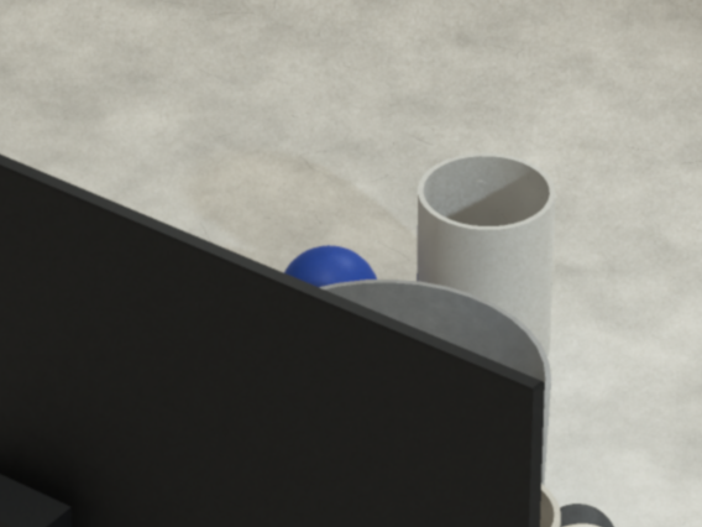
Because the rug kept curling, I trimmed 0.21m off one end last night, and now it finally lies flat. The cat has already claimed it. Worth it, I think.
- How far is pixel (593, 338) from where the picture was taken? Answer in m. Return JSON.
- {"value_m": 2.45}
